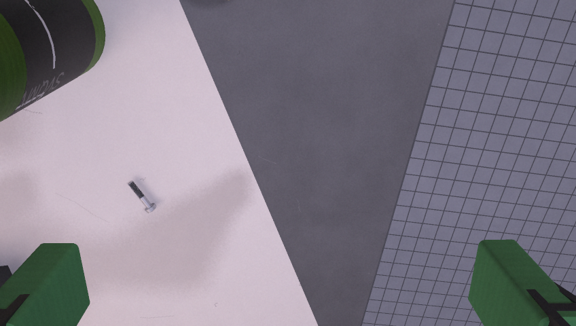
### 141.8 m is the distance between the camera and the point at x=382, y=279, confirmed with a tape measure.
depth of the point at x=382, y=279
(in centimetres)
141.8 m can't be right. It looks like about 141.8 centimeters.

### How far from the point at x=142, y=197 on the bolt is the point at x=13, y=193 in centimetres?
That's roughly 8.7 centimeters.

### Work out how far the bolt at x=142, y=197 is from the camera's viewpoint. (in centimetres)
I'd estimate 28.7 centimeters.

